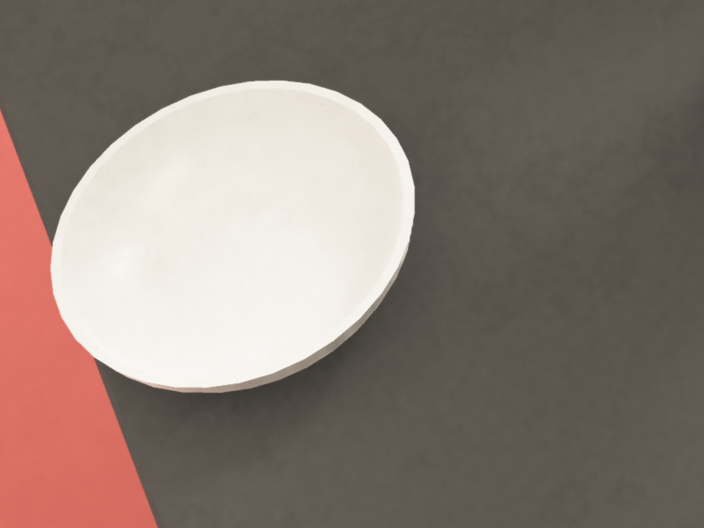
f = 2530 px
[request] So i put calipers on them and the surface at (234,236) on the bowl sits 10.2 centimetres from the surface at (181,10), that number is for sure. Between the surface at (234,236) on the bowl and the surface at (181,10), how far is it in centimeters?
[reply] 10.2 centimeters.
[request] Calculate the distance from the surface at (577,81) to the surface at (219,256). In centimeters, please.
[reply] 11.9 centimeters.
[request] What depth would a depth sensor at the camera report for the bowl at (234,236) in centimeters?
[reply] 75.3 centimeters.
